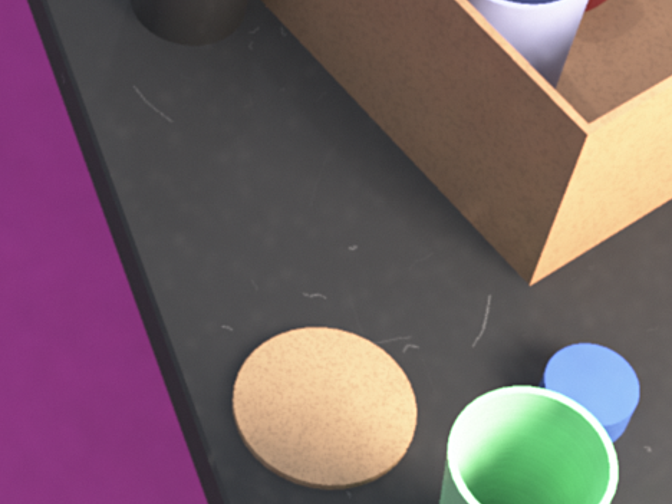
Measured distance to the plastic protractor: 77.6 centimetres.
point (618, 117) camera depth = 111 centimetres
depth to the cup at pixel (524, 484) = 108.9 centimetres
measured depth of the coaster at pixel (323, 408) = 113.2 centimetres
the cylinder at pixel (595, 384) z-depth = 114.4 centimetres
